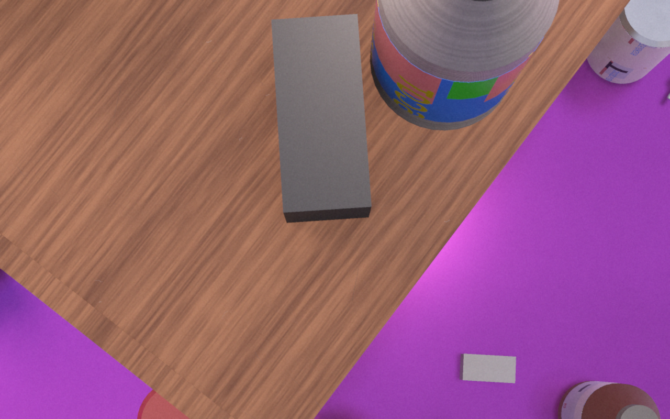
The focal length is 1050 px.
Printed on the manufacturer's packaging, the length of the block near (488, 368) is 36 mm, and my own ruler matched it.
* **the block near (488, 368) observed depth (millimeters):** 688
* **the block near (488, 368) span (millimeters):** 36
